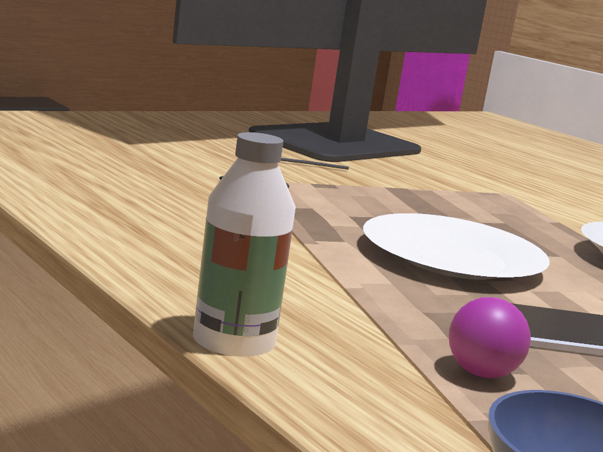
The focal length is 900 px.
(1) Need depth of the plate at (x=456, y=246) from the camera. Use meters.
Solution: About 0.88 m
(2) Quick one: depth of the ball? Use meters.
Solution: About 0.584 m
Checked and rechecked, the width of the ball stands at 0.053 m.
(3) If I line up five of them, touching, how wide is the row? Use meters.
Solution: 0.265 m
